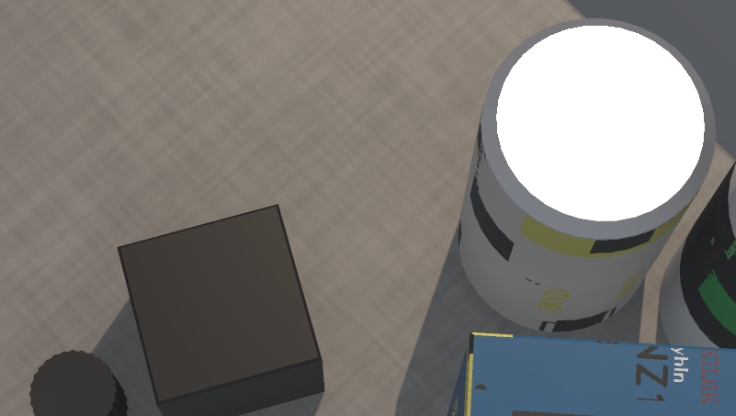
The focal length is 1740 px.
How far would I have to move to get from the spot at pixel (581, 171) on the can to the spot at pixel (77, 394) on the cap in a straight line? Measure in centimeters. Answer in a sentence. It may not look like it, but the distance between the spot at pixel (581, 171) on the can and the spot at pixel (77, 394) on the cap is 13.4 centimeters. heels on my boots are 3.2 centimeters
The answer is 13.4 centimeters.
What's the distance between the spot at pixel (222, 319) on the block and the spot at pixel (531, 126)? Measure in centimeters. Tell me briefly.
Straight line: 8.9 centimeters.
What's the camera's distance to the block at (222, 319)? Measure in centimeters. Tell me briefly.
Depth: 39.7 centimeters.
